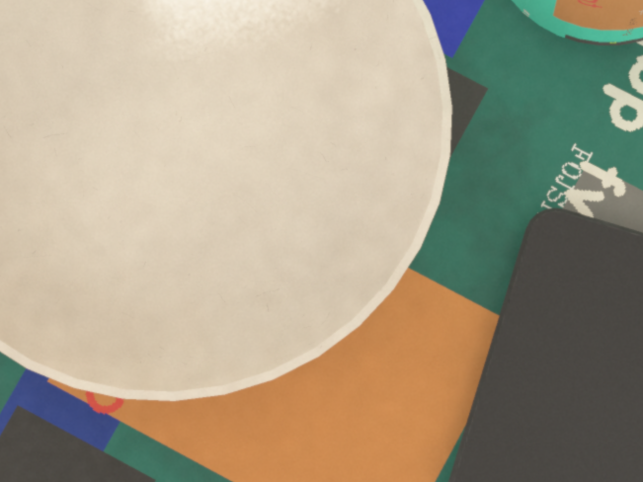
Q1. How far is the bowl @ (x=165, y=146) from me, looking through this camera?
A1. Close to 97.9 cm.

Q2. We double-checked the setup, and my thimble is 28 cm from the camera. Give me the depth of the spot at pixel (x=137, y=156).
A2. The camera is 97.8 cm from the spot at pixel (x=137, y=156).

